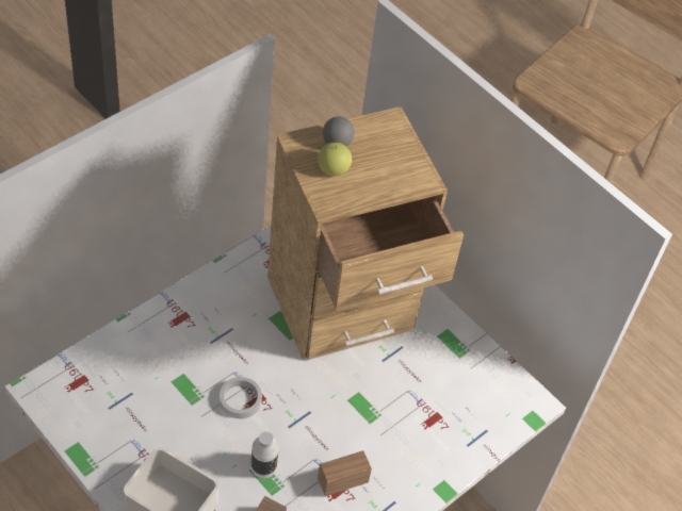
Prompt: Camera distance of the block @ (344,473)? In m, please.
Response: 2.65 meters

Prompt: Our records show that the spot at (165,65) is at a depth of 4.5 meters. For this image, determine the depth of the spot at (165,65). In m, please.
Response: 4.5 meters

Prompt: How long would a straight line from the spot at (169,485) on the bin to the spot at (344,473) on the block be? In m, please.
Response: 0.37 meters

